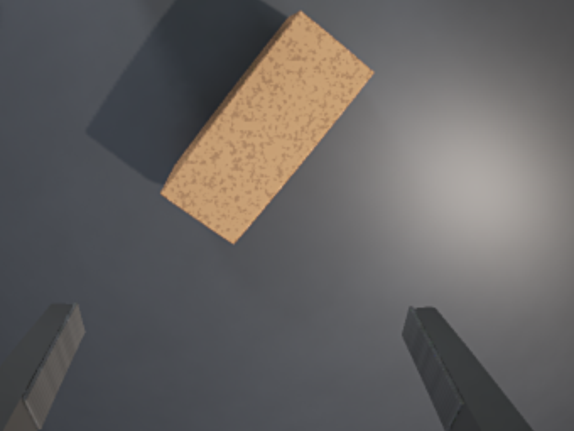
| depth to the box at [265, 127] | 20.6 cm |
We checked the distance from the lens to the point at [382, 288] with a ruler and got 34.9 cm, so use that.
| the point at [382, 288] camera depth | 34.9 cm |
